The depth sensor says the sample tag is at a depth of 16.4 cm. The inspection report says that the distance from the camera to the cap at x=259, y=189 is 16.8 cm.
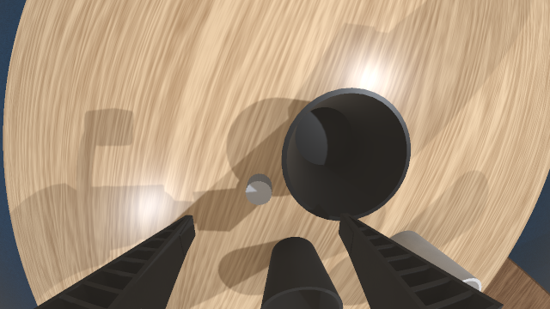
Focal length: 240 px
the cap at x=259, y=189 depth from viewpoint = 16.8 cm
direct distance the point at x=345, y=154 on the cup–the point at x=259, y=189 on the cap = 6.8 cm
